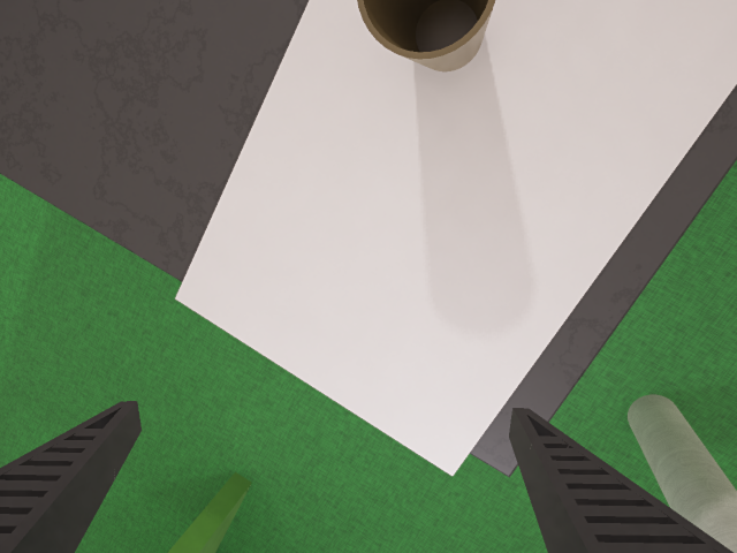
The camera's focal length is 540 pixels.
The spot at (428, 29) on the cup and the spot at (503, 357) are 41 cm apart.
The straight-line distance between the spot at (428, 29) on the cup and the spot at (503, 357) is 41 cm.
